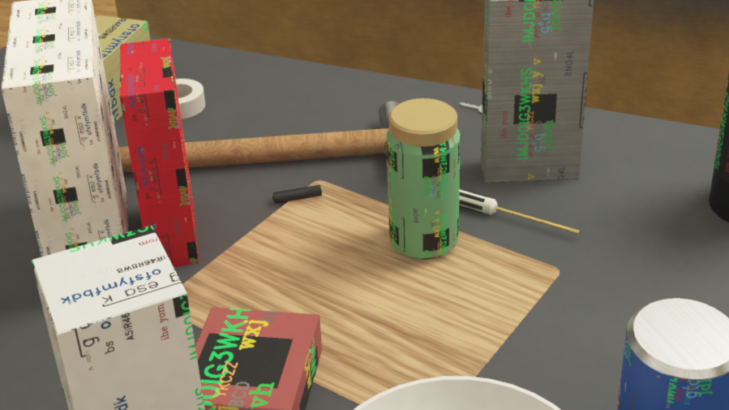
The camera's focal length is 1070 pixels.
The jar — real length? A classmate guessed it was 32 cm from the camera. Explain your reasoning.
Depth: about 89.7 cm
Endpoints: (423, 98), (423, 258)
Size in the image = 258 - 98 = 160 px
True size = depth * size in the image / focal length = 89.7 * 160 / 1070 = 13.4 cm
